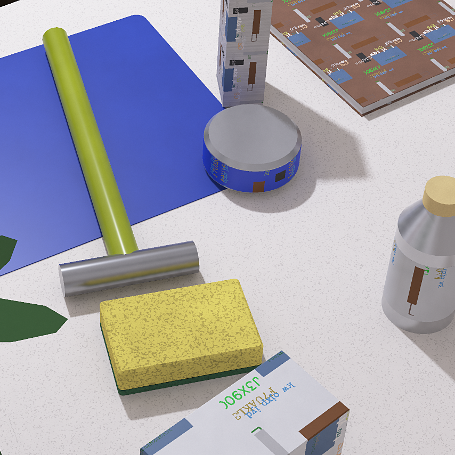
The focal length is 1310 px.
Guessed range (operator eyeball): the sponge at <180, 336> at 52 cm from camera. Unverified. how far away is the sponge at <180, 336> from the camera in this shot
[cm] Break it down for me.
Actual size ≈ 7.5 cm
Opposite edges: (173, 289), (190, 382)
Size in pixels = √((190 - 173)² + (382 - 289)²) = 95 px
Depth = focal length × actual size / size in pixels = 1310 × 7.5 / 95 = 103.4 cm
